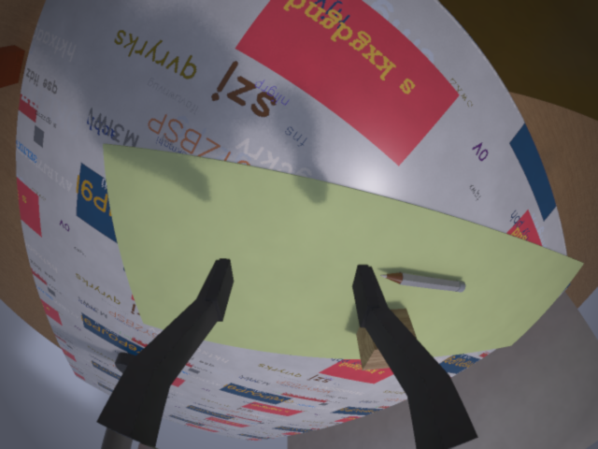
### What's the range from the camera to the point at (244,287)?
19.9 cm.

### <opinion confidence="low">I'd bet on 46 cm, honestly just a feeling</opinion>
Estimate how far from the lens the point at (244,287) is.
19.9 cm.

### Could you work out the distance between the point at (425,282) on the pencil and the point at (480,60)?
17 cm.

